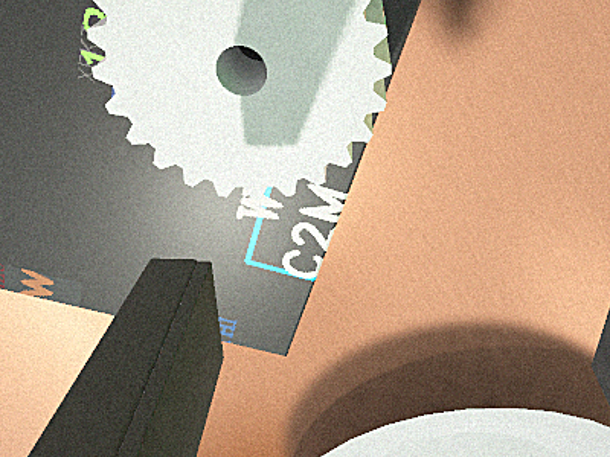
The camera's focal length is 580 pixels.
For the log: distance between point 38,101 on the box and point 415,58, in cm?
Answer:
Approx. 10 cm.
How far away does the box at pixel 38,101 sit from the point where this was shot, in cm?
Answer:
Approx. 14 cm.
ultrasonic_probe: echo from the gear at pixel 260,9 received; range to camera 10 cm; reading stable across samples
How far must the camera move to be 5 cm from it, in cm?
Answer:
5 cm.
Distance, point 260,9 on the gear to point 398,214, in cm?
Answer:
Approx. 10 cm.
